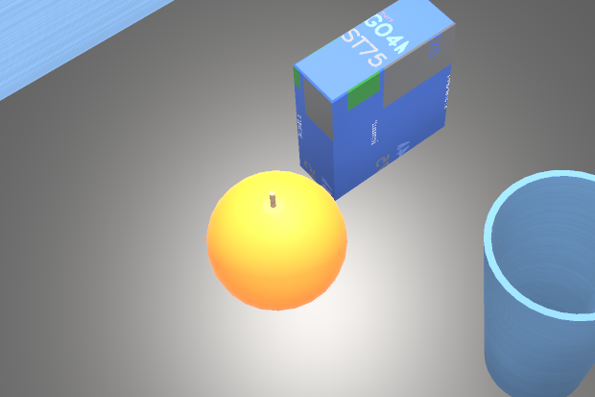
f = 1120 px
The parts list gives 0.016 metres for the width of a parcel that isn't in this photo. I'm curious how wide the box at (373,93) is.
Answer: 0.095 metres
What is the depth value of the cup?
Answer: 0.509 metres
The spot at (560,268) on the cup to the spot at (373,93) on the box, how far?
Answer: 0.119 metres
